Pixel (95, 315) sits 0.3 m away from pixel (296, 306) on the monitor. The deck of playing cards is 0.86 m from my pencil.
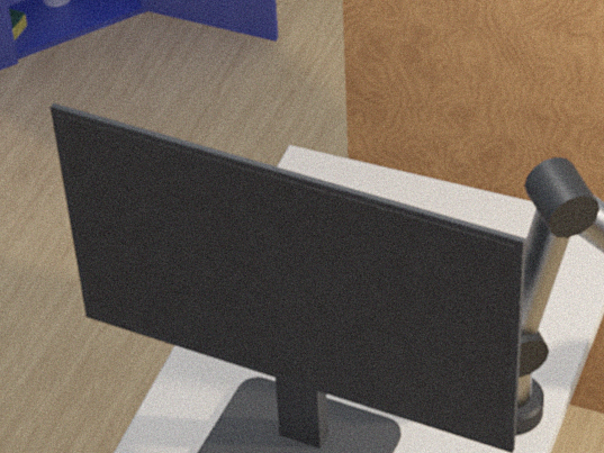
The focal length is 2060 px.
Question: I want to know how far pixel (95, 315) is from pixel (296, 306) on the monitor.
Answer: Measured in 3D, the distance from pixel (296, 306) on the monitor to pixel (95, 315) is 0.3 m.

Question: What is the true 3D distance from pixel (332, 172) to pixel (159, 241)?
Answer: Going straight from pixel (332, 172) to pixel (159, 241) covers 0.56 m.

